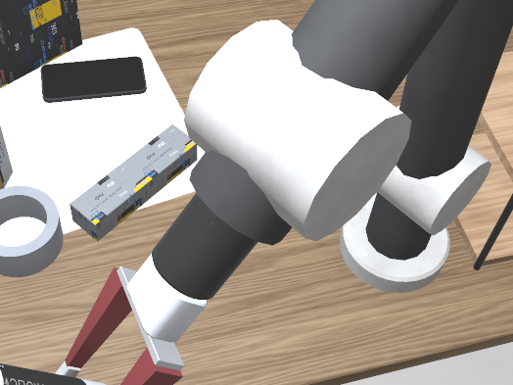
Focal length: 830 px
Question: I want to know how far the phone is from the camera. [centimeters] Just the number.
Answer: 120

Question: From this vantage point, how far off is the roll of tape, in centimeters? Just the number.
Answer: 105

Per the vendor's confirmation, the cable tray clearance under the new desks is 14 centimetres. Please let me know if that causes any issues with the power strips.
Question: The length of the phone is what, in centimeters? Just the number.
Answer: 15

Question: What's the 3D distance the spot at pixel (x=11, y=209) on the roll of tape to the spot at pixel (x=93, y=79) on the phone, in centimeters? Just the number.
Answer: 25

